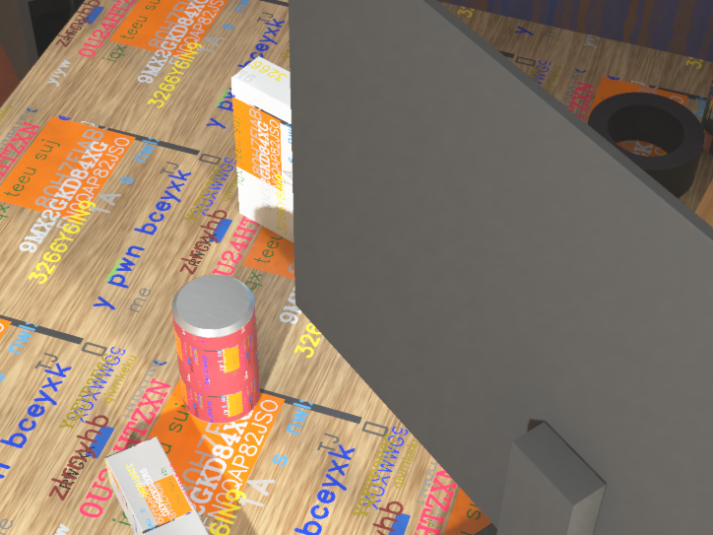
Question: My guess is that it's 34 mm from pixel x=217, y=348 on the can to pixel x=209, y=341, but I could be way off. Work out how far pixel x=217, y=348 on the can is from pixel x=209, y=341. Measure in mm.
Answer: I get 10 mm.

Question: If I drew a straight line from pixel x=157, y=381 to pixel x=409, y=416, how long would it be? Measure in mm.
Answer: About 290 mm, straight-line.

